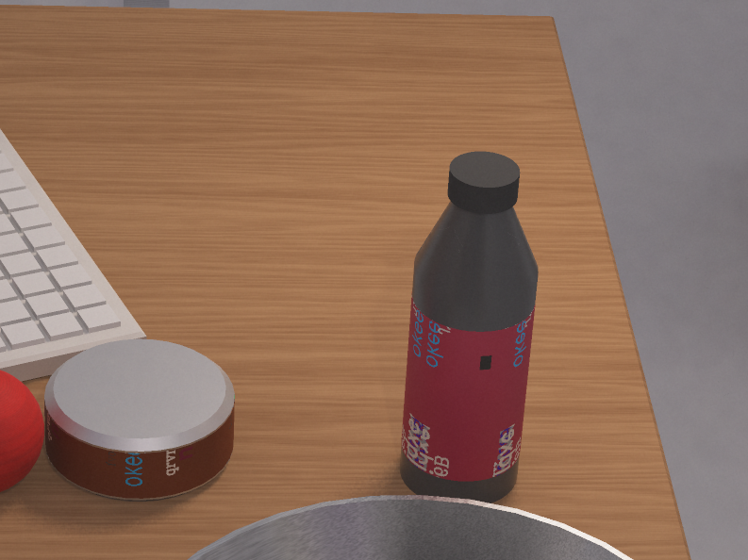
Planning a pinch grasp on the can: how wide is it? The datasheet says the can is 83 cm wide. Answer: About 83 millimeters, going by the photo. Is 83 cm a typo?
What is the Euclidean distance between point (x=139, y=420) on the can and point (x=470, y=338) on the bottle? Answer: Around 154 millimeters.
